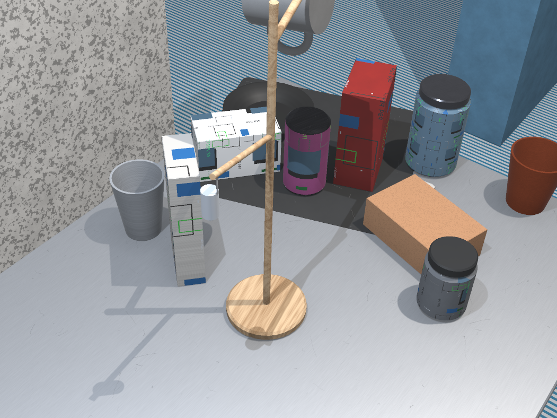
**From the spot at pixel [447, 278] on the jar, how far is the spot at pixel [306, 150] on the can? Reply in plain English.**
289 millimetres

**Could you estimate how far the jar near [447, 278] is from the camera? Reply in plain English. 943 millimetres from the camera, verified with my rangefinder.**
943 millimetres.

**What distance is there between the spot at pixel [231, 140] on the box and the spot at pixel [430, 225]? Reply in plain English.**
I get 317 millimetres.

